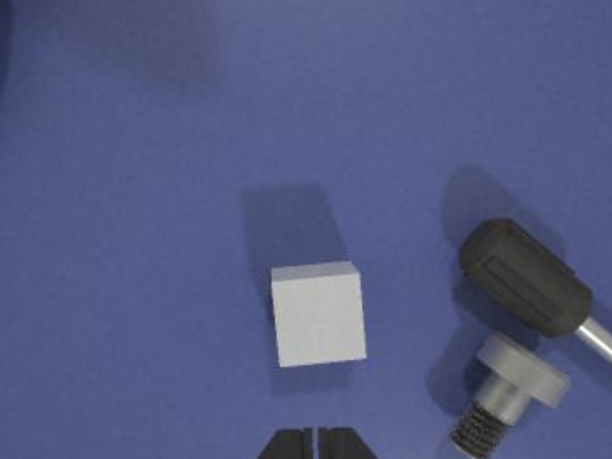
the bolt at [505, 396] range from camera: 21.3 centimetres
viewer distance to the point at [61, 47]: 21.8 centimetres
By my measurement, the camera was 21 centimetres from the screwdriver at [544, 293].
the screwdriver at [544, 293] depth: 21 centimetres
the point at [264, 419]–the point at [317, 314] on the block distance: 5.6 centimetres
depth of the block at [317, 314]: 20.2 centimetres
